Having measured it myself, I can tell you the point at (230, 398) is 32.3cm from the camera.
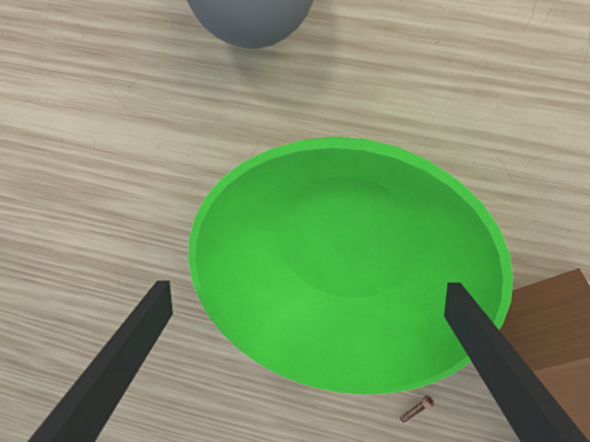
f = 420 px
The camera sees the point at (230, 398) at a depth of 32.3cm.
